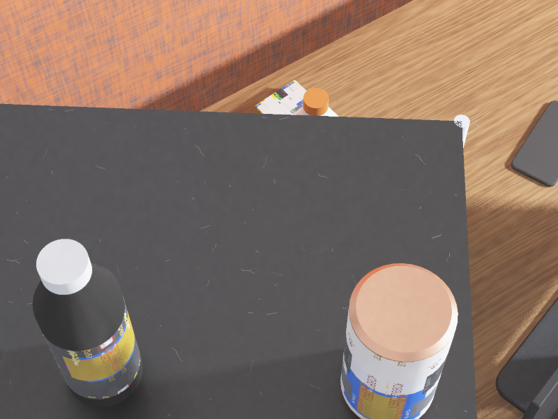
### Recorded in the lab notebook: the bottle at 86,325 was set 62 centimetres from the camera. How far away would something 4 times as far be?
248 centimetres

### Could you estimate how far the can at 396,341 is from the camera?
61.2 centimetres

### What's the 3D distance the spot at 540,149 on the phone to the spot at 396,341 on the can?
99.1 centimetres

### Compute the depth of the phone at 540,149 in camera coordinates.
153.5 centimetres

